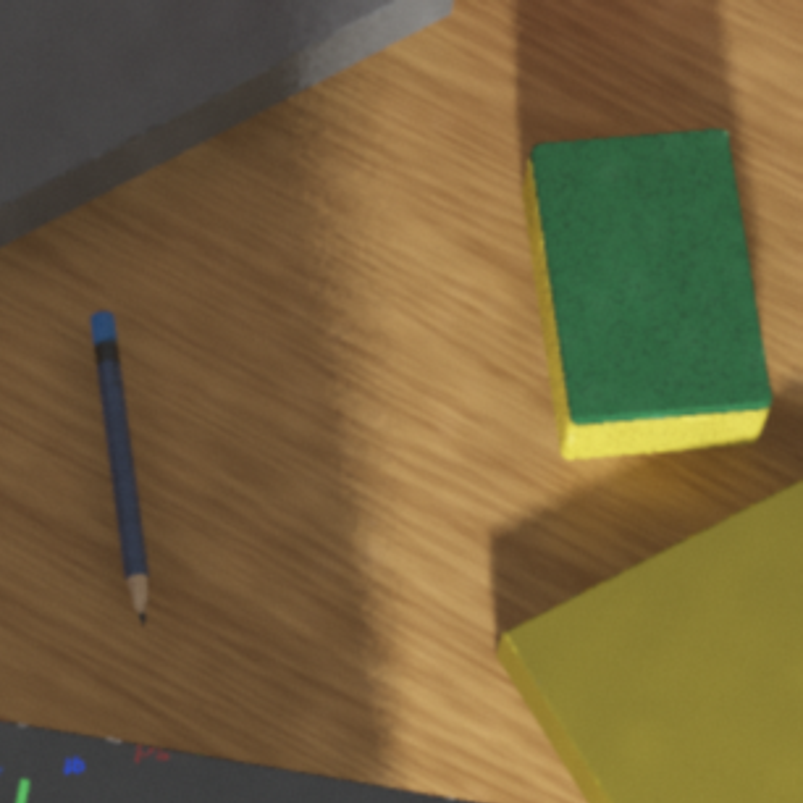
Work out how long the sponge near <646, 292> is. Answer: 0.1m
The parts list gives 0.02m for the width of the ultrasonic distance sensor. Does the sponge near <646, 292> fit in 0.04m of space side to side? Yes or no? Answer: no
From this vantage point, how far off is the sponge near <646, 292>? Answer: 1.55m
